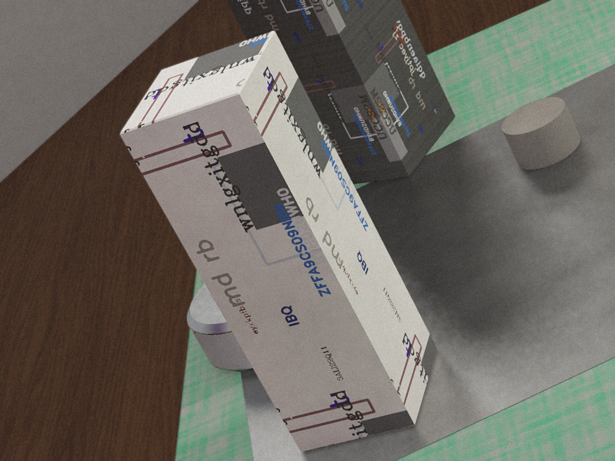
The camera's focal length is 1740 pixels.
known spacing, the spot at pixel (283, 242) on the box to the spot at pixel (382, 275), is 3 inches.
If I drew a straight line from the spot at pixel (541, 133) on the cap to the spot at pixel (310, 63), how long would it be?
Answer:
about 6.4 inches
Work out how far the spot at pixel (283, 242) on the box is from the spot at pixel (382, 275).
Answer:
3 inches
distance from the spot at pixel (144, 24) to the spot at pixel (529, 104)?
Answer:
about 132.7 inches
